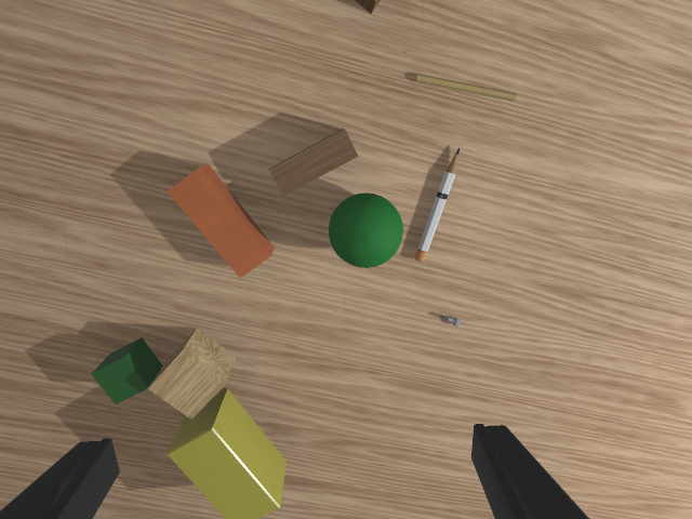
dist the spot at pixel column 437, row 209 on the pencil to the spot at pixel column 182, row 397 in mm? 244 mm.
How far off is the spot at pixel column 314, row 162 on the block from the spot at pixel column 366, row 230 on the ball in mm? 62 mm.
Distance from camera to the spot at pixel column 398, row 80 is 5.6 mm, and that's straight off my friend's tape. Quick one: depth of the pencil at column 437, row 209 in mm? 336 mm.
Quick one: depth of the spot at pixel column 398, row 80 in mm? I think there's been a mix-up: it looks like 316 mm, not 5.6 mm.
